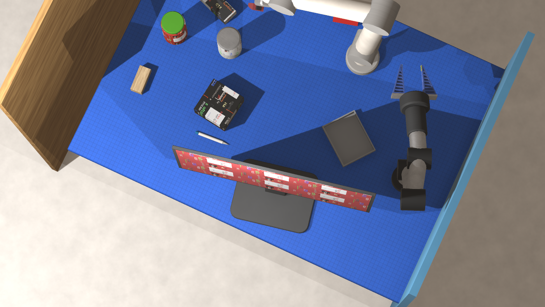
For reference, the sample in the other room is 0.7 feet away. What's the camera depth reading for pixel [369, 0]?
The camera is 18.5 feet from pixel [369, 0].
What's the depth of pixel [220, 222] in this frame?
Maybe 18.1 feet.
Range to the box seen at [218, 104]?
About 15.8 feet.
